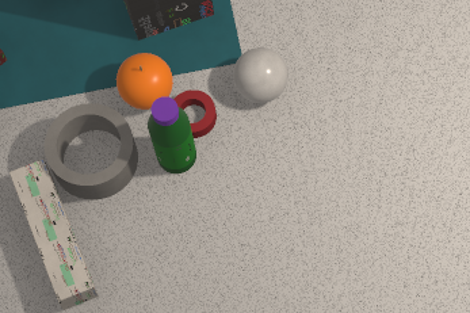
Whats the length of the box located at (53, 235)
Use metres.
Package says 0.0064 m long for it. Roughly 0.18 m. The 0.0064 m figure must have the wrong number or unit.
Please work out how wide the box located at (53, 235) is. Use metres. 0.04 m
